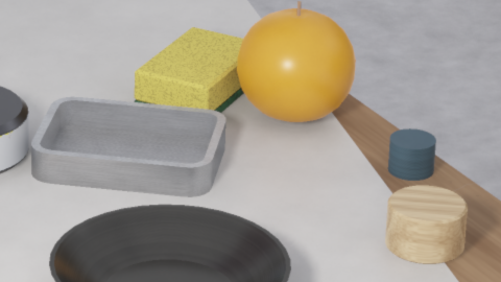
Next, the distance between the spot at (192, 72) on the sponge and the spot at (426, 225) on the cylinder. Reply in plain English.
The distance is about 0.25 m.
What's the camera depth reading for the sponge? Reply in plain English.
1.56 m.
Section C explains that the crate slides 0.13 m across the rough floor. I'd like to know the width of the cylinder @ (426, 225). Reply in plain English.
I'd put it at 0.05 m.
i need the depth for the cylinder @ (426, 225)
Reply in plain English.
1.38 m, roughly.
